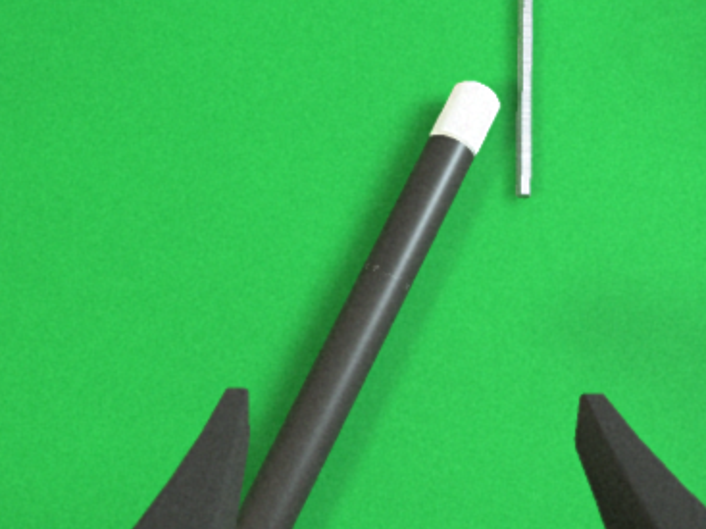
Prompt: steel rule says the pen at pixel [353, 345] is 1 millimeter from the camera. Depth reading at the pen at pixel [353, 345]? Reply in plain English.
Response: 1 millimeter can't be right. It looks like about 183 millimeters.

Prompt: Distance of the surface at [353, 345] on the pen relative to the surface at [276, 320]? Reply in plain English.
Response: I'd say 19 millimeters.

